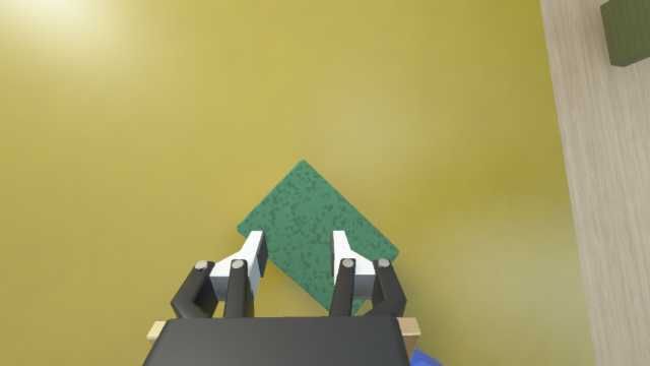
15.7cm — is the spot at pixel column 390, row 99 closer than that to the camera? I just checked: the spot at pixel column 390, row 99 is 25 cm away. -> nope
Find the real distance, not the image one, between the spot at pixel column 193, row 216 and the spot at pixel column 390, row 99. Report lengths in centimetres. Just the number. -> 21.1
